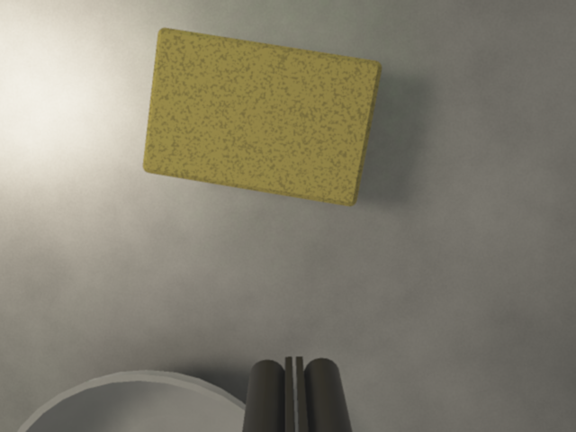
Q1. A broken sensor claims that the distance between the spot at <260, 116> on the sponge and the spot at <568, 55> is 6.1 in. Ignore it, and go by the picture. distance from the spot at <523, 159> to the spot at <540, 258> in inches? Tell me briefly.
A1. That's roughly 1.9 in.

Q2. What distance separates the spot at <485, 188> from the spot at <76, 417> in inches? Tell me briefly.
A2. I'd say 8.9 in.

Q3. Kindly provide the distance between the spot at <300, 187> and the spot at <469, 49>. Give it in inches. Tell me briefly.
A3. ~4 in

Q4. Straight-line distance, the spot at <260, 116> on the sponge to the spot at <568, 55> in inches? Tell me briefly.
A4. It's about 5.6 in.

